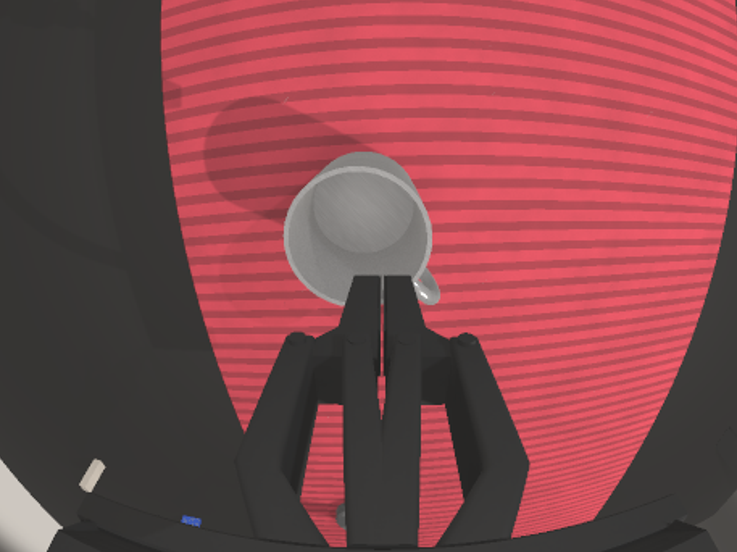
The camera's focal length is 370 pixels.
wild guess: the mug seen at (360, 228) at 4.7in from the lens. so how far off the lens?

about 11.9in

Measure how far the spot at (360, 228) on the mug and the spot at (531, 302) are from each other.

about 7.1in

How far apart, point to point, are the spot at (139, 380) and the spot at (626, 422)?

about 73.1in

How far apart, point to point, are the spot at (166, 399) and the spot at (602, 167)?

about 73.5in

